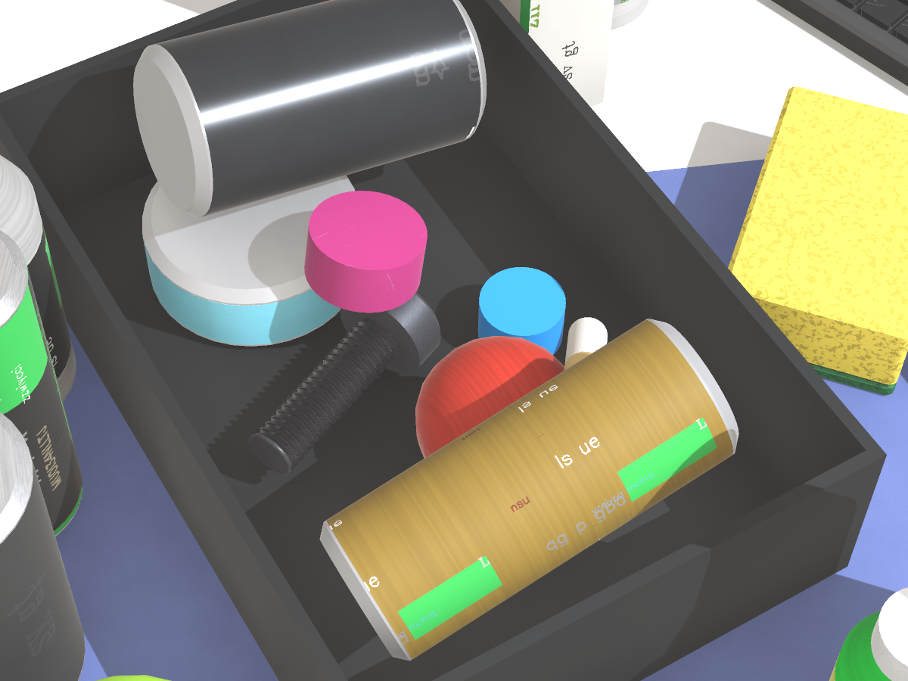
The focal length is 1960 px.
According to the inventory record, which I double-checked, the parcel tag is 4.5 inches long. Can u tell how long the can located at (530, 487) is 5.2 inches
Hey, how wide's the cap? 1.7 inches
